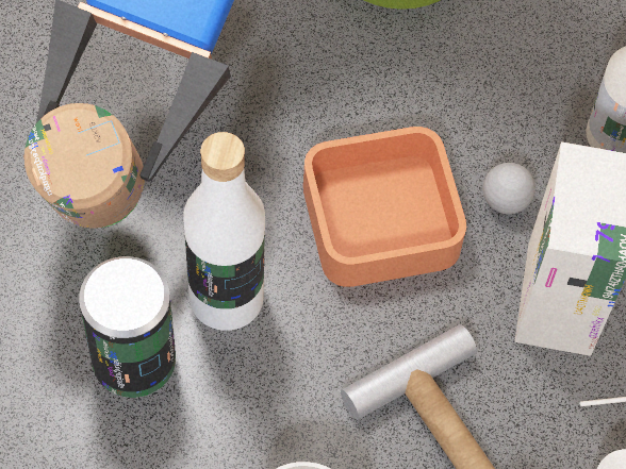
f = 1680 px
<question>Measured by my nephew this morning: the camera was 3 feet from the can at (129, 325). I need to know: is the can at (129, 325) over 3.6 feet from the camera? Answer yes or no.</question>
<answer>no</answer>
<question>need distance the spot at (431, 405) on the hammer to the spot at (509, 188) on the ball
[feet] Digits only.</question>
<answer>0.5</answer>
